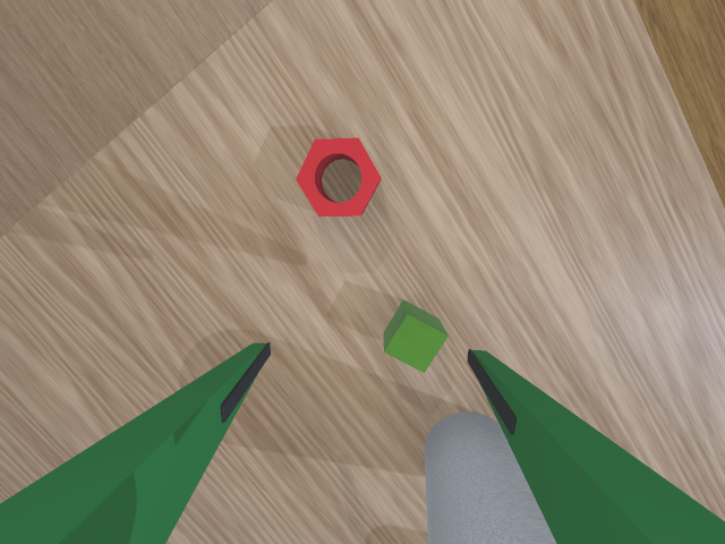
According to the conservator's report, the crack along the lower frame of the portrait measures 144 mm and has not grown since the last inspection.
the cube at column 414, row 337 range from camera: 166 mm
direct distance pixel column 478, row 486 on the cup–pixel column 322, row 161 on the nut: 179 mm
